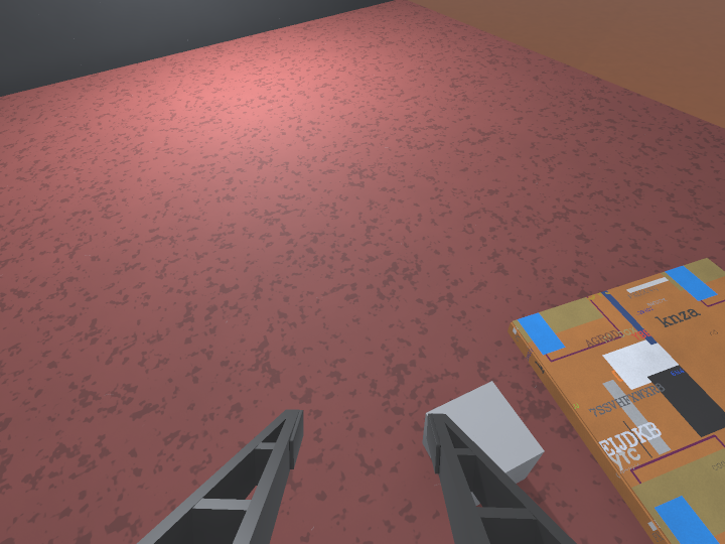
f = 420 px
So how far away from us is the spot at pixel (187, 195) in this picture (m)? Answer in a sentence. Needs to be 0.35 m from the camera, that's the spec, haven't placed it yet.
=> I'd estimate 0.437 m.
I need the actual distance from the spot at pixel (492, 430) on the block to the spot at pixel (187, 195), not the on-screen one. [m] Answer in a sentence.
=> They're about 0.37 m apart.
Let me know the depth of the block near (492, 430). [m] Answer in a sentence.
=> It's 0.212 m away.
